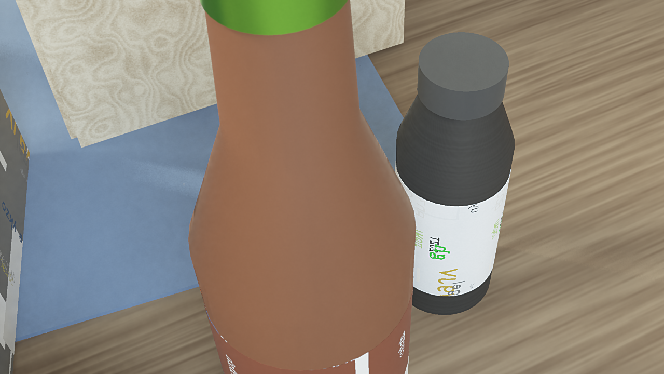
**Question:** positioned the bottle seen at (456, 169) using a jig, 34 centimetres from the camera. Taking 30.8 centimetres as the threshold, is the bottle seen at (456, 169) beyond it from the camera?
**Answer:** Yep.

